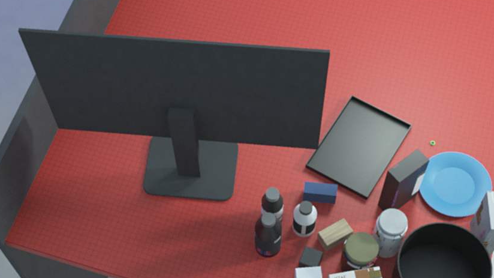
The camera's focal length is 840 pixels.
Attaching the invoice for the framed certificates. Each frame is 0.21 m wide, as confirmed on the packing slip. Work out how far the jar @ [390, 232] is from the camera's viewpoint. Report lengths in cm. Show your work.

True size ≈ 6.3 cm
Opposite edges: (375, 228), (402, 237)
Size in the image = √((402 − 375)² + (237 − 228)²) = 28 px
Depth = focal length × true size / size in the image = 840 × 6.3 / 28 = 189.0 cm
